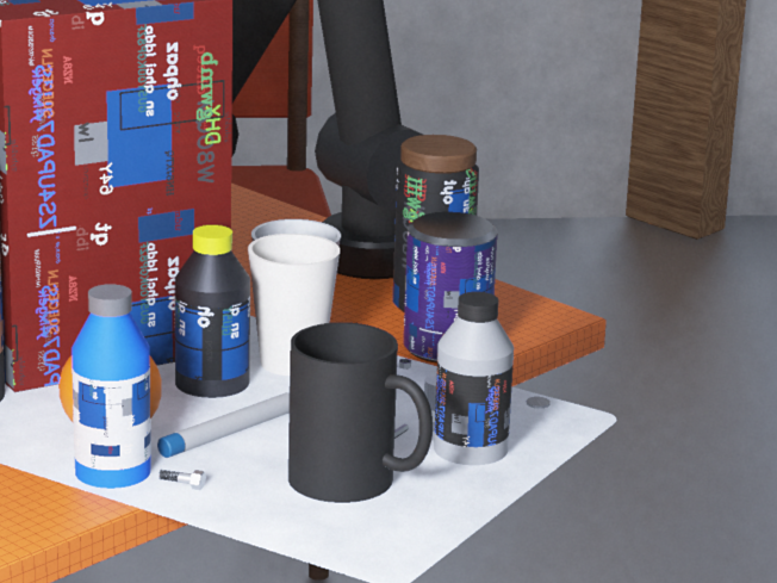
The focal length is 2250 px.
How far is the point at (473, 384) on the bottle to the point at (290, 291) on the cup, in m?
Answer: 0.2
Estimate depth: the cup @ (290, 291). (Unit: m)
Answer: 1.78
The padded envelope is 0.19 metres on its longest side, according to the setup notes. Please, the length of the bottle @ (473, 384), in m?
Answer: 0.13
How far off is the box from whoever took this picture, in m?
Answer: 1.73
